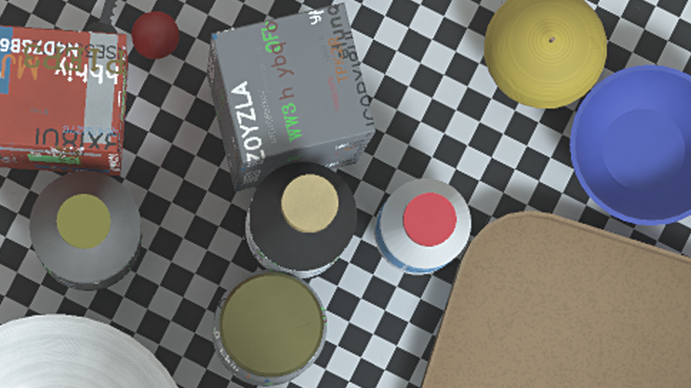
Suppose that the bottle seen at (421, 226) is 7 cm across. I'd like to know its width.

7 cm.

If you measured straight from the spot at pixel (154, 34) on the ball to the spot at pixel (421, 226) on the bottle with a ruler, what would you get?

24 cm.

